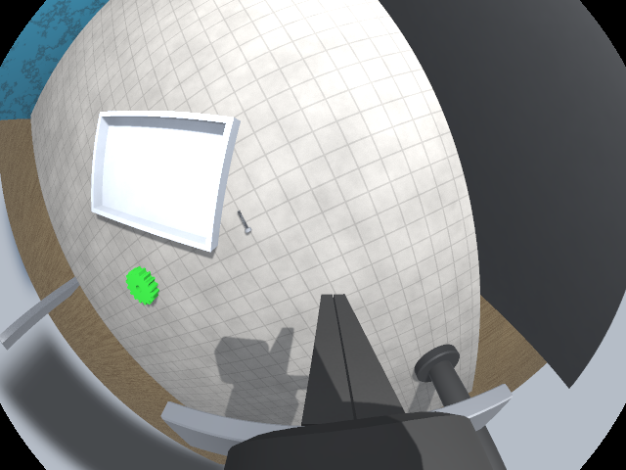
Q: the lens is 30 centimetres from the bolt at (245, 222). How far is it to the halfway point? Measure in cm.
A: 15 centimetres
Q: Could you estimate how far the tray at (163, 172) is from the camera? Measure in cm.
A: ~27.6 centimetres
